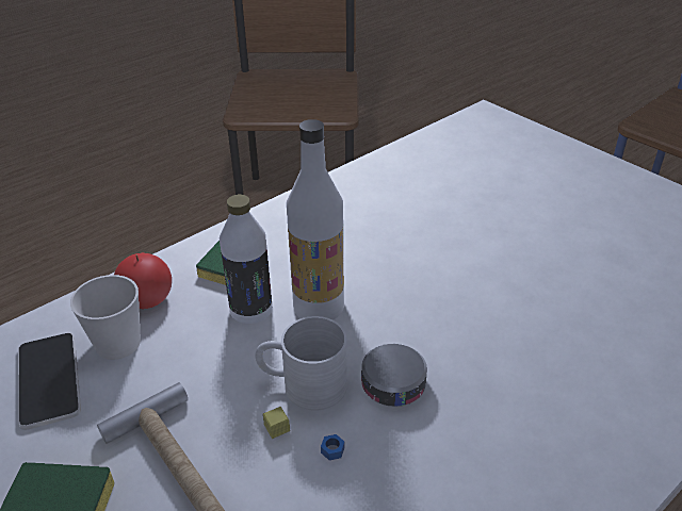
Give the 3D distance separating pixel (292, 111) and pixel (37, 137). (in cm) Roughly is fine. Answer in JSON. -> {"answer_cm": 144}
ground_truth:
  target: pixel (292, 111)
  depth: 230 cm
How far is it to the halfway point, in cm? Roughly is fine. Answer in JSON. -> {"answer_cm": 115}
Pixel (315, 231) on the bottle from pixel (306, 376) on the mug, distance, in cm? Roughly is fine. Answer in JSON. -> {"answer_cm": 19}
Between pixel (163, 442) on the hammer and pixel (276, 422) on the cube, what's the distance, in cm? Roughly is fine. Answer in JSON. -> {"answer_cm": 13}
